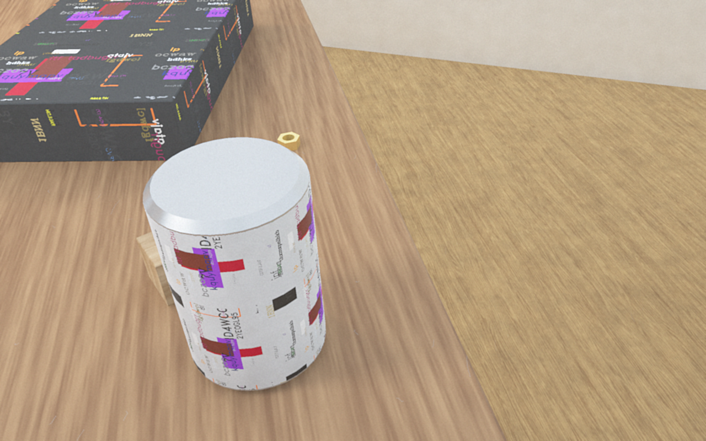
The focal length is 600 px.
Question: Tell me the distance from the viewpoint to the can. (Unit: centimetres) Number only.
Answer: 25.1

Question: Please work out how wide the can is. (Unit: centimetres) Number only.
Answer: 7

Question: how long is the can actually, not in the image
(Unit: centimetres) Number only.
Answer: 12.5

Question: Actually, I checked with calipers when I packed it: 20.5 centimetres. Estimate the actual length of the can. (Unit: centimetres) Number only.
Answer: 20.5

